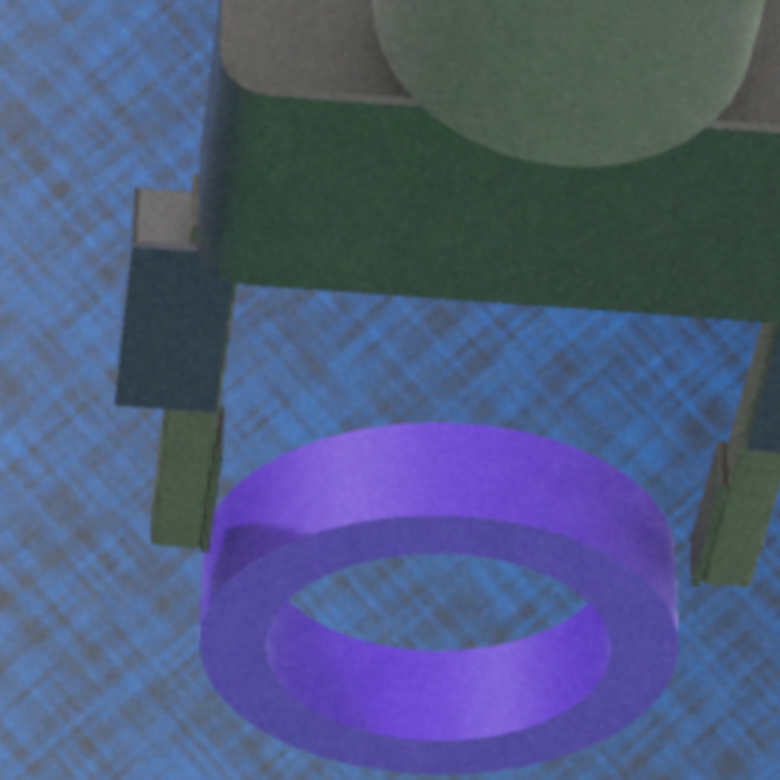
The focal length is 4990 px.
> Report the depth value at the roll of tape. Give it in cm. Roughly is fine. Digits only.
106
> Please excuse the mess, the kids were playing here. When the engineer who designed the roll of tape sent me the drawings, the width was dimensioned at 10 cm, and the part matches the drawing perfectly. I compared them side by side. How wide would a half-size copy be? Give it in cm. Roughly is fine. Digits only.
5
